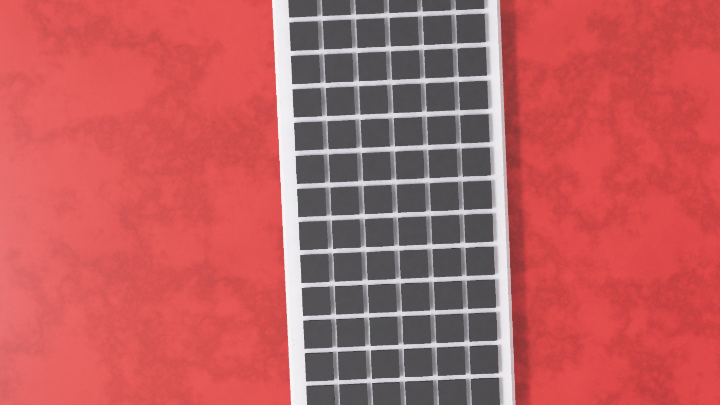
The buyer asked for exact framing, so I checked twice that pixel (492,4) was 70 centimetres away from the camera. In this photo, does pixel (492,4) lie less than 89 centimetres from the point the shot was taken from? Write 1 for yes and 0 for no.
1

